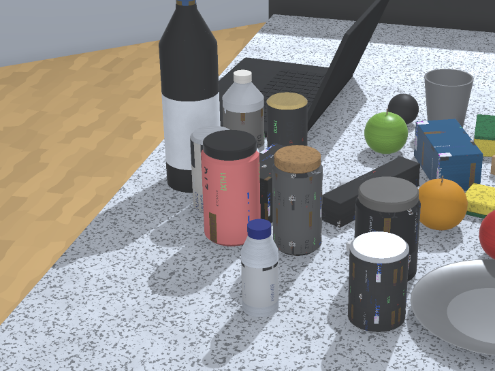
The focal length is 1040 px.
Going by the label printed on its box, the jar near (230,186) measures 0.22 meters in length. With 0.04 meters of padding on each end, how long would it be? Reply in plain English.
That would be 0.3 meters.
